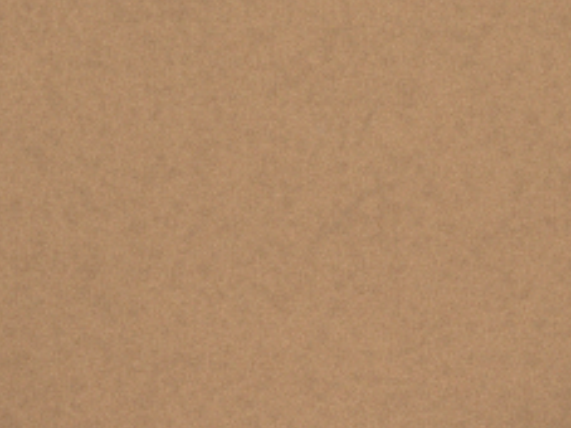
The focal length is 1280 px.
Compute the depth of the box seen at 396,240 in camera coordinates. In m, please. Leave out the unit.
0.1
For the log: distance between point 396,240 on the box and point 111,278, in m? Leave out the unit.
0.023
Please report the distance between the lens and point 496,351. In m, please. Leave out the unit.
0.101
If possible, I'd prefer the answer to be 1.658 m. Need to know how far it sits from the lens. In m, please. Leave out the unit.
0.101
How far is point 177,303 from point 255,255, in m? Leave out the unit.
0.007
